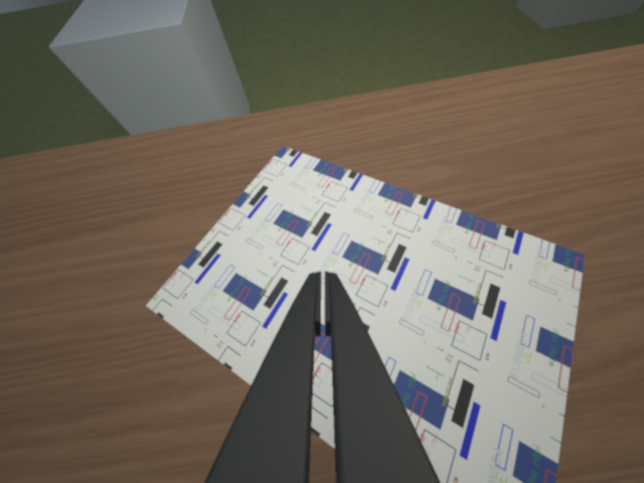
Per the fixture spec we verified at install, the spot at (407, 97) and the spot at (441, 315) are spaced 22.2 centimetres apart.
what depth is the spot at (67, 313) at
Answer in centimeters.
The depth is 17.1 centimetres.
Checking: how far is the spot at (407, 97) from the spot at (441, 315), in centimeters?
Using the given value, 22.2 centimetres.
